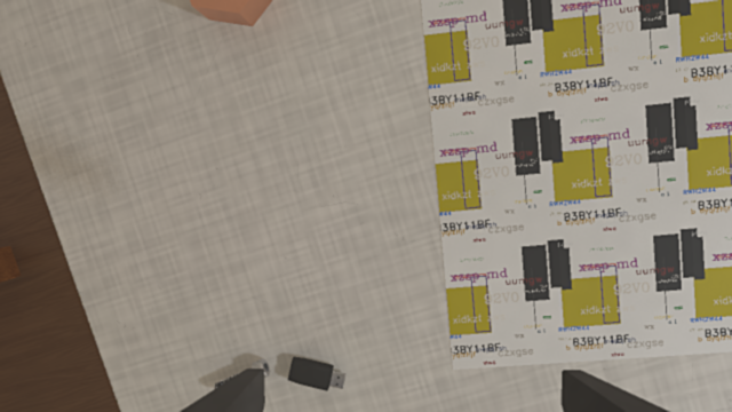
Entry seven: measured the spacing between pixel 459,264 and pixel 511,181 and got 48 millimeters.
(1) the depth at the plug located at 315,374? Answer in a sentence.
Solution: In camera coordinates, the plug located at 315,374 has a depth of 240 millimeters.
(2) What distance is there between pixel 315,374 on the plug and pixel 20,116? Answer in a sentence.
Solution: As the crow flies, pixel 315,374 on the plug to pixel 20,116 is 202 millimeters.
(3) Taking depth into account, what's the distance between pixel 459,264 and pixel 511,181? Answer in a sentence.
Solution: The direct distance between pixel 459,264 and pixel 511,181 works out to 48 millimeters.
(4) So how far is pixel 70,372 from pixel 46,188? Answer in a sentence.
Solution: The segment joining pixel 70,372 and pixel 46,188 has a length of 1128 millimeters.
